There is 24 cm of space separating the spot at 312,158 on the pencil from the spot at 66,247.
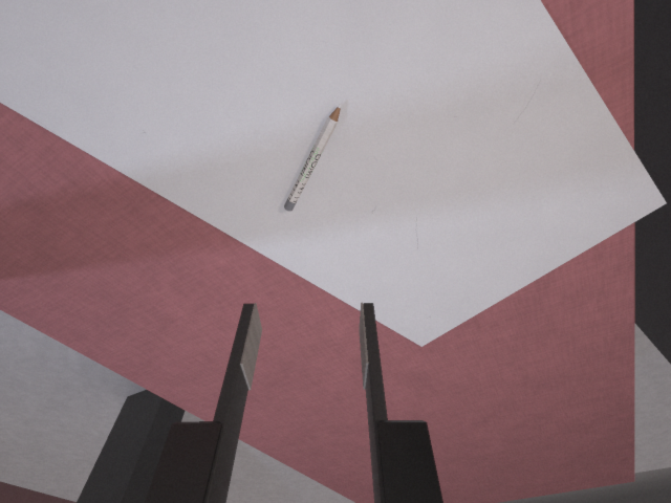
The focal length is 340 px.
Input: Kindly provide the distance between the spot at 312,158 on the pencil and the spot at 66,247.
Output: No need to estimate: it's 24 cm.
